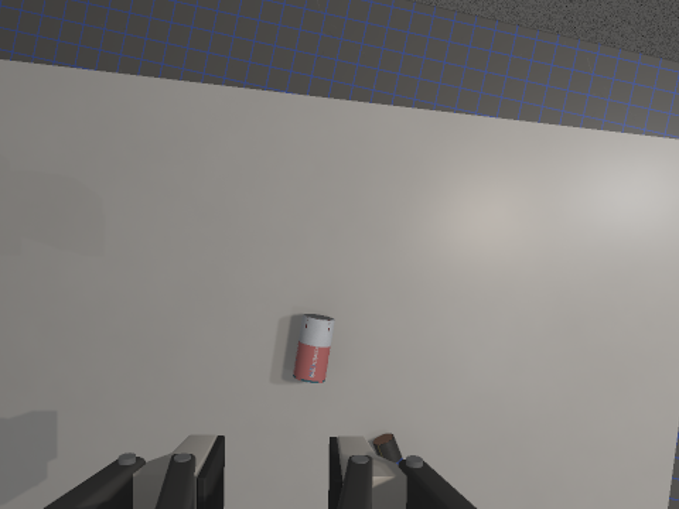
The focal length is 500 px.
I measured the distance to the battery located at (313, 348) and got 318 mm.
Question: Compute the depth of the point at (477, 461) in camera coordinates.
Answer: 347 mm

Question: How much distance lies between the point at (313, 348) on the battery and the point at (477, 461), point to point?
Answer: 141 mm

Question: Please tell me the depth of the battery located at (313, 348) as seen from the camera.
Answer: 318 mm

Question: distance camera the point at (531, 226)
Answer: 345 mm

